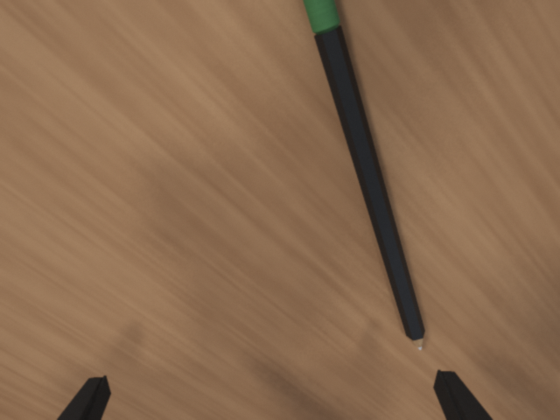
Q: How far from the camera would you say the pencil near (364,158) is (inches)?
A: 5.1
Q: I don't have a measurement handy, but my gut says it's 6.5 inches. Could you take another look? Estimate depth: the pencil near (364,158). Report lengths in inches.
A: 5.1
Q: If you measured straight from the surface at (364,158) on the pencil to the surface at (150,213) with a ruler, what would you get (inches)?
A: 3
